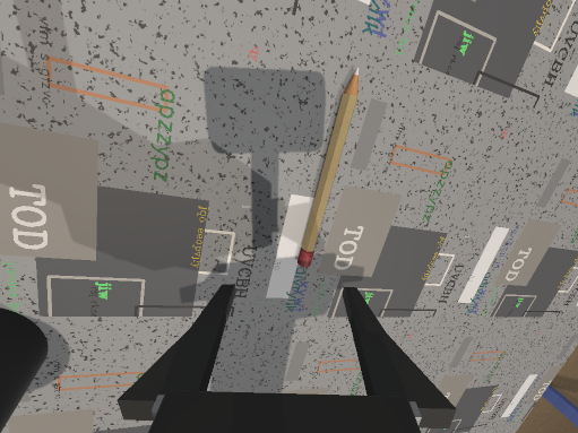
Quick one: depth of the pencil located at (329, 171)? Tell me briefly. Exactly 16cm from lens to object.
It's 16cm.

